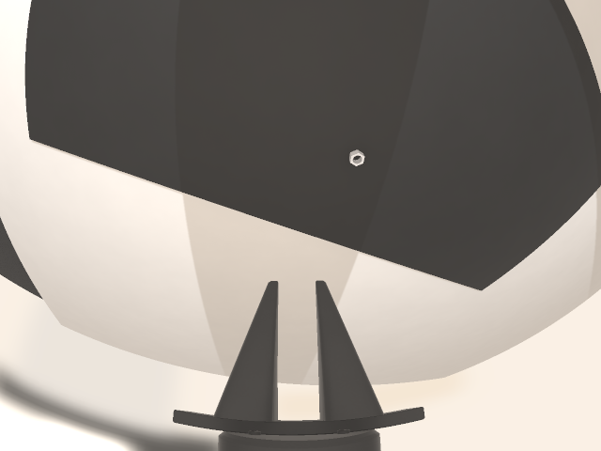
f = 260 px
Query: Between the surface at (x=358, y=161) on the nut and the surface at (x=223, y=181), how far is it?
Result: 10.1 cm
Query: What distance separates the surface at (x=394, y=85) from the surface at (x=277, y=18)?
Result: 8.2 cm
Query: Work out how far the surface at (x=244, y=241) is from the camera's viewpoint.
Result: 24.7 cm
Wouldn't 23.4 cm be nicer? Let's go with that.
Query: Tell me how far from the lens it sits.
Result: 24.7 cm
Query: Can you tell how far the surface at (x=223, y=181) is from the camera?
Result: 19.1 cm
